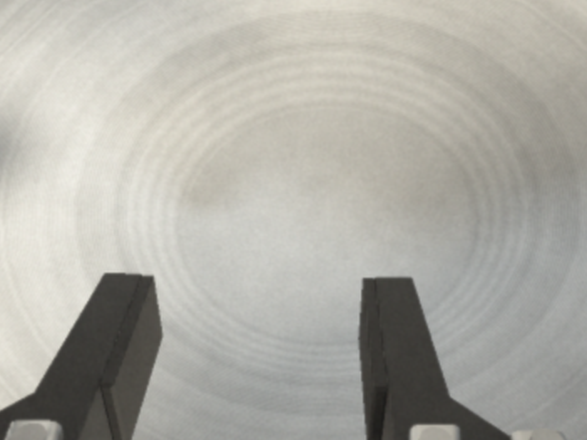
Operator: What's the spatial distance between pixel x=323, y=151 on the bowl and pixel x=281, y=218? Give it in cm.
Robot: 2.1 cm or so.
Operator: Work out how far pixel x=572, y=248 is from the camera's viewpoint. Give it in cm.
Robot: It's about 14.5 cm away.
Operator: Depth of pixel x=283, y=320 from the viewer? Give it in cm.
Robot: 17.1 cm.
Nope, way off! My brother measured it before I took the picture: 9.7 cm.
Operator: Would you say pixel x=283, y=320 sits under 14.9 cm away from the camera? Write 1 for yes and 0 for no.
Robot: 1
